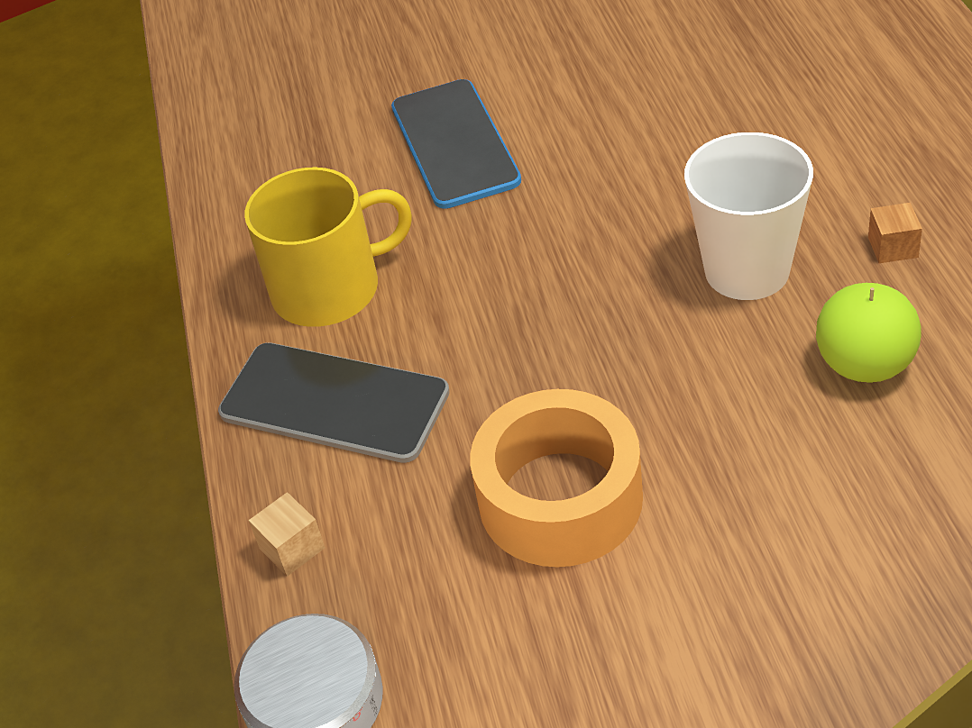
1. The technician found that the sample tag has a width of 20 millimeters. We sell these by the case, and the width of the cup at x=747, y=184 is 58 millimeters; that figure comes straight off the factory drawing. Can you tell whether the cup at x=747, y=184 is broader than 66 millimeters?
no
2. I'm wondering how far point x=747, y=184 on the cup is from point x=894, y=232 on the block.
81 millimeters
